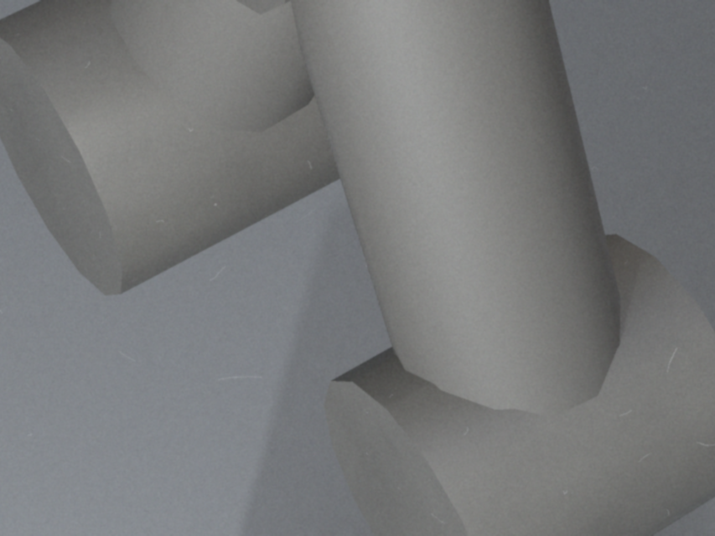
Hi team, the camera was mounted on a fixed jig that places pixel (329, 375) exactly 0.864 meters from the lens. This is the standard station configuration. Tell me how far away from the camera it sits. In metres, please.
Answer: 0.864 meters.
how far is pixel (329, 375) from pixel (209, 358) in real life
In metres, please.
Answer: 0.047 meters.
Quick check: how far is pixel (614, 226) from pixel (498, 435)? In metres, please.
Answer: 0.292 meters.
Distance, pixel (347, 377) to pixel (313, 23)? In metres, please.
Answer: 0.123 meters.
